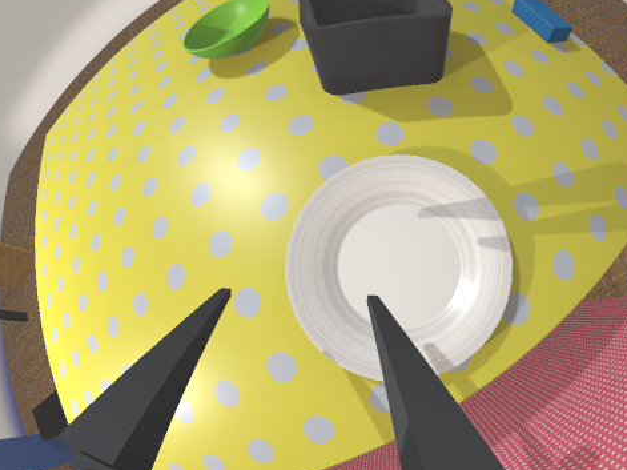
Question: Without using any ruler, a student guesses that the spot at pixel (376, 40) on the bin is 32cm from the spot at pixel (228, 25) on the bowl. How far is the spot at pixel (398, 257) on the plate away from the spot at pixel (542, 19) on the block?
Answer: approximately 34.8cm

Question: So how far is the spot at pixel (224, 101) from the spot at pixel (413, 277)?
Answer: approximately 26.2cm

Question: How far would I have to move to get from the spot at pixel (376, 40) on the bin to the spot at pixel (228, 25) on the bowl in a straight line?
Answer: approximately 26cm

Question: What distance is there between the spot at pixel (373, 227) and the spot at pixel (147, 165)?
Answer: approximately 26.7cm

